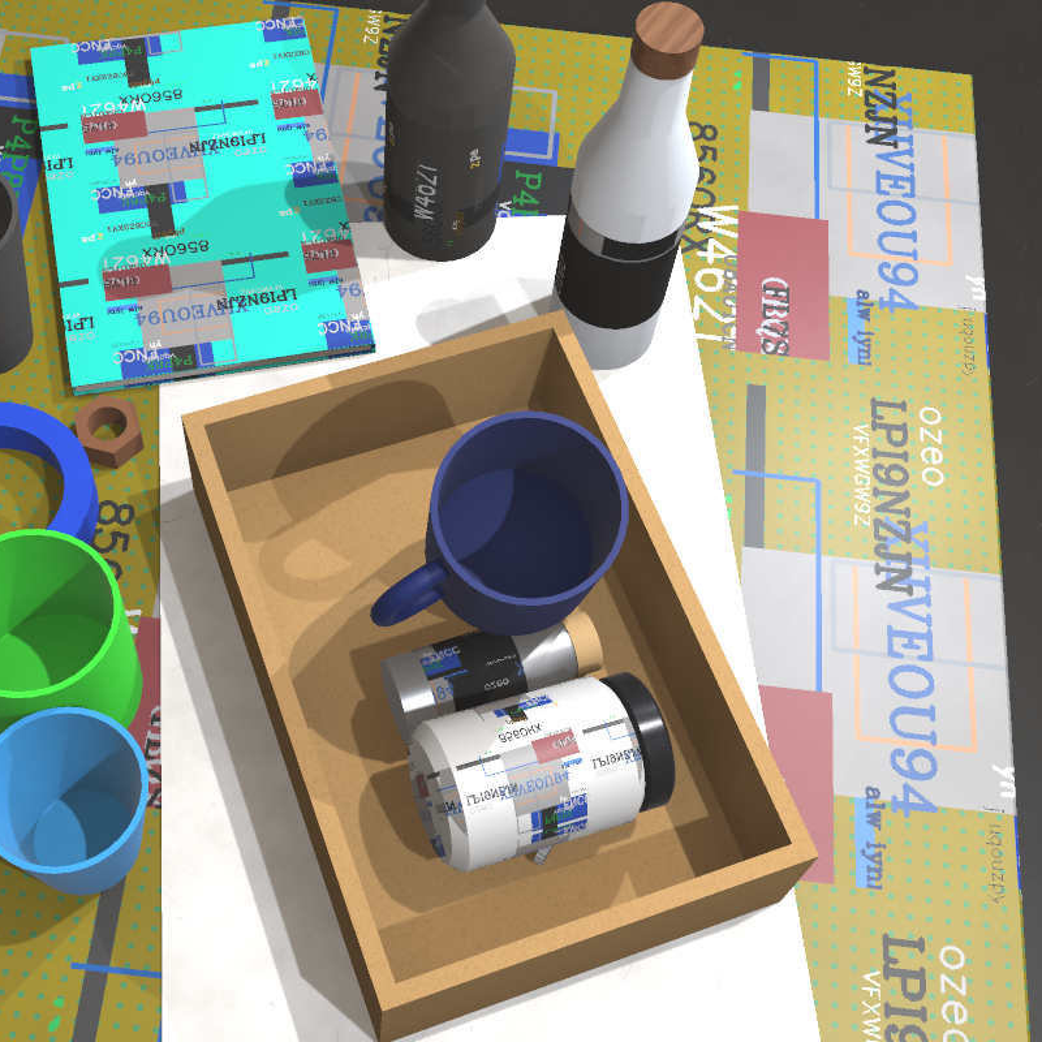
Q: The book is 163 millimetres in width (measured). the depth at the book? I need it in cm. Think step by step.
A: Physical size = 16.3 cm (from the question)
Edges: (52, 222), (338, 181)
Apparent size = √((338 − 52)² + (222 − 181)²) = 289 px
Focal length ≈ 1700 px
Depth = focal length × physical size ÷ apparent size = 1700 × 16.3 ÷ 289 = 95.9 cm
